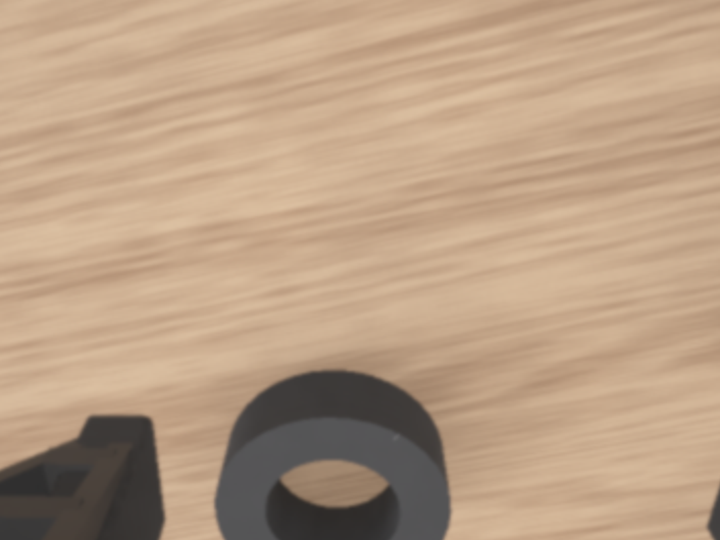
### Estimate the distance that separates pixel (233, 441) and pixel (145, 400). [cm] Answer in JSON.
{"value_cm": 2.6}

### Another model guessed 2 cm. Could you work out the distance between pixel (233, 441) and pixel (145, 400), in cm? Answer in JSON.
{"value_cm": 2.6}

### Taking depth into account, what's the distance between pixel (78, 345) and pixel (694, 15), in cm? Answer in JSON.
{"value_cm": 15}

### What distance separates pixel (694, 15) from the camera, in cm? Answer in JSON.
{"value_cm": 14.4}

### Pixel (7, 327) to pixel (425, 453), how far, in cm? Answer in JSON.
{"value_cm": 10.2}

